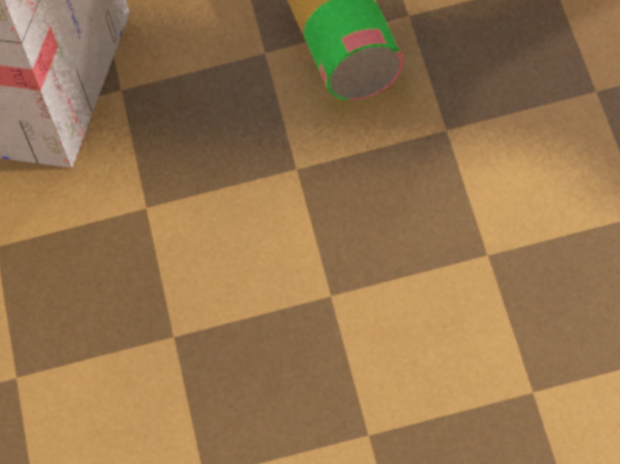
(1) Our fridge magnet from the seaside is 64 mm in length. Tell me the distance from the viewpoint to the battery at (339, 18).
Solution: 622 mm
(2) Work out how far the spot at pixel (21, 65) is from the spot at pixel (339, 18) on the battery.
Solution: 102 mm
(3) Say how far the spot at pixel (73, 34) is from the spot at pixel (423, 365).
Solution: 153 mm
